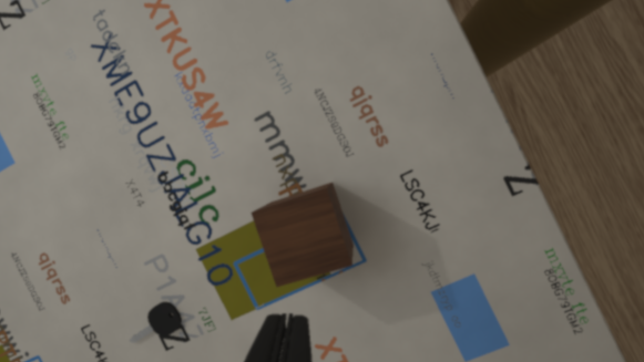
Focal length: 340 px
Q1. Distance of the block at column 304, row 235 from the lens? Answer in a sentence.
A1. Relative to the camera, the block at column 304, row 235 sits at a depth of 20.6 cm.

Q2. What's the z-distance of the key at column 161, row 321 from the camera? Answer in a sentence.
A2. In camera coordinates, the key at column 161, row 321 has a depth of 27.2 cm.

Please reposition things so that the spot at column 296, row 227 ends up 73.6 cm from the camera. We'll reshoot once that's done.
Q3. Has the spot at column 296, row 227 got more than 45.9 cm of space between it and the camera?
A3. No.

